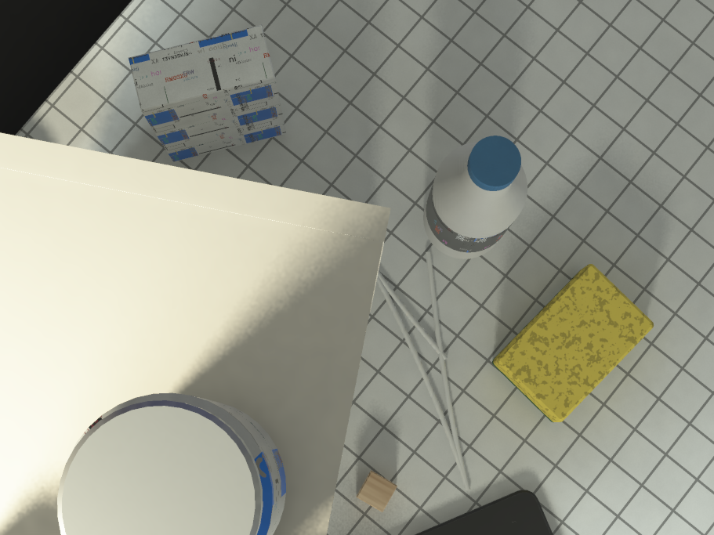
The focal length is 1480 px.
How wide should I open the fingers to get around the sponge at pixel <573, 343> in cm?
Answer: It measures about 6.4 cm.
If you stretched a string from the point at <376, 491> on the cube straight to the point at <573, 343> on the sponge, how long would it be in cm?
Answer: Straight line: 17.3 cm.
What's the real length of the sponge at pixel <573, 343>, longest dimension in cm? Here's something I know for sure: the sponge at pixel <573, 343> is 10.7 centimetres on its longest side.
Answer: 10.7 cm end to end.
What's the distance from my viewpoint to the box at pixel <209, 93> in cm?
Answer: That's 98 cm.
